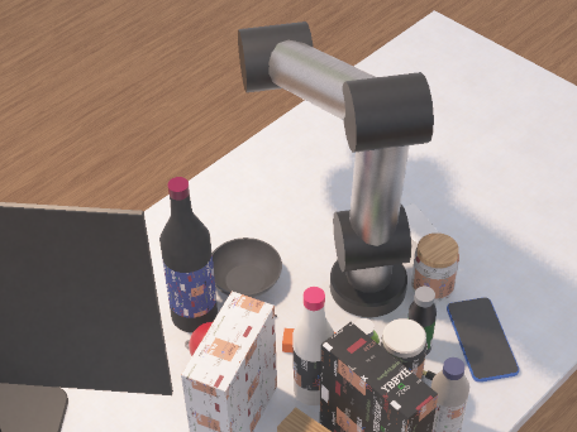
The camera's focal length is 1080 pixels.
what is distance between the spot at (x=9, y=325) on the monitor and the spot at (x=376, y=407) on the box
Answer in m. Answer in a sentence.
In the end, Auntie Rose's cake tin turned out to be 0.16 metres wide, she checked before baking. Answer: Between the spot at (x=9, y=325) on the monitor and the spot at (x=376, y=407) on the box, the distance is 0.49 metres.
